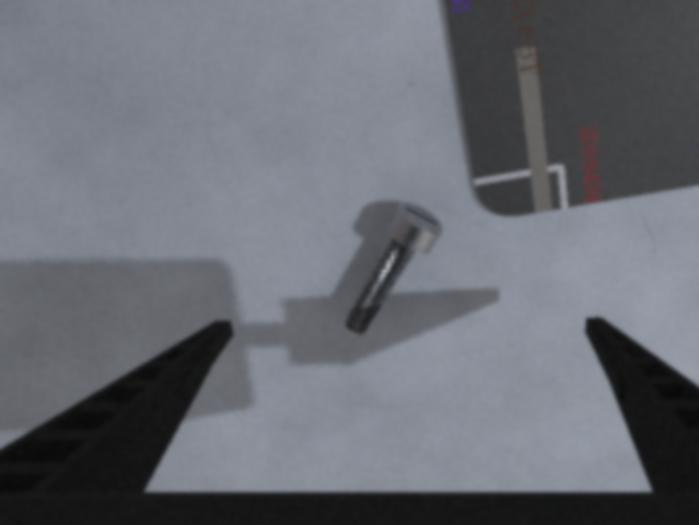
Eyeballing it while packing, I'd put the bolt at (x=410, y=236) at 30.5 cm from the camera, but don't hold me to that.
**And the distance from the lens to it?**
approx. 12.5 cm

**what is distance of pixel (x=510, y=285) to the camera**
approx. 14.4 cm

